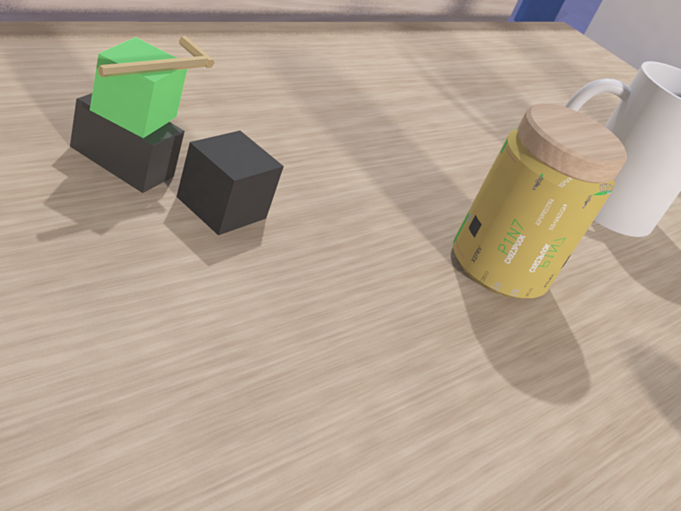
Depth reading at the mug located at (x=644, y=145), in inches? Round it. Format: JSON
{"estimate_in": 22}

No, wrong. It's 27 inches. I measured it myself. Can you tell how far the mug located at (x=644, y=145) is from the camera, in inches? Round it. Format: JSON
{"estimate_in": 27}

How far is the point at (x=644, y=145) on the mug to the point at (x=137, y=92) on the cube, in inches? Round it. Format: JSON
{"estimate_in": 17}

